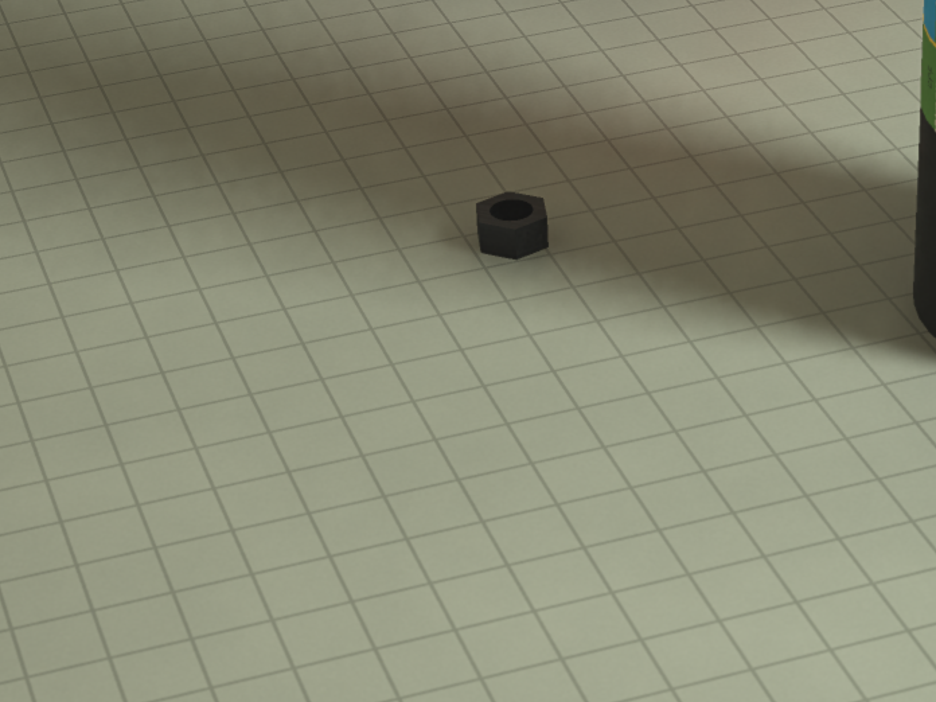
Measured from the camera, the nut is 53.8 cm away.
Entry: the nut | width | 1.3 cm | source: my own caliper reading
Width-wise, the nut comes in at 1.3 cm.
